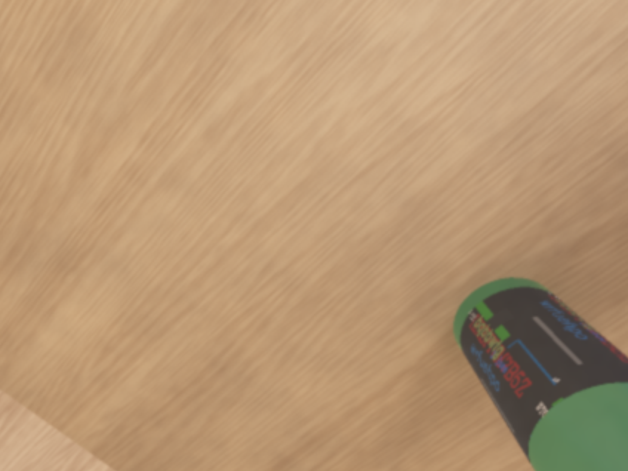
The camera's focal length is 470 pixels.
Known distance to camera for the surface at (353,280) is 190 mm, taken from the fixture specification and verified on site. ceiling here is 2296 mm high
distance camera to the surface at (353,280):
190 mm.
